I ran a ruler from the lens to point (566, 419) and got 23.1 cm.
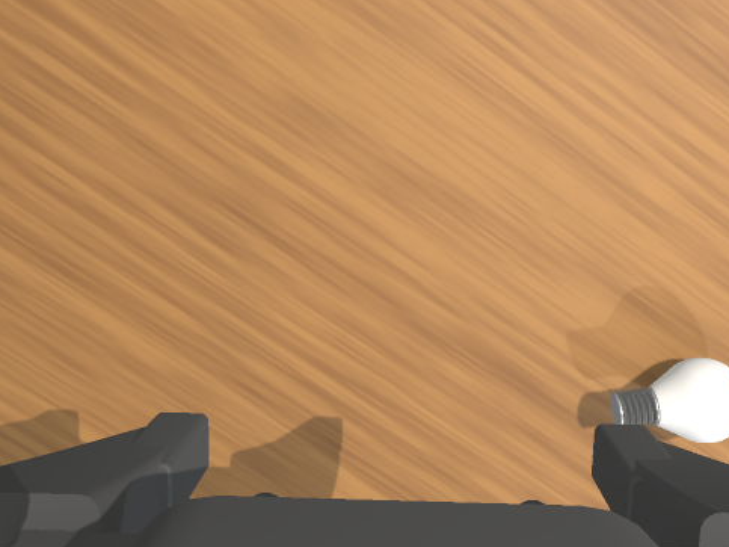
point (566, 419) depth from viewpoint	23.1 cm
